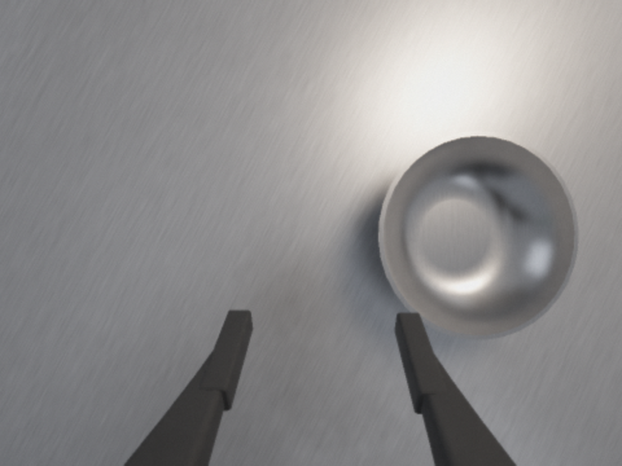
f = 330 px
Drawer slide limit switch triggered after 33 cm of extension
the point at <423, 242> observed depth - 24 cm
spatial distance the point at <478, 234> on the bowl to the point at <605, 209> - 11 cm
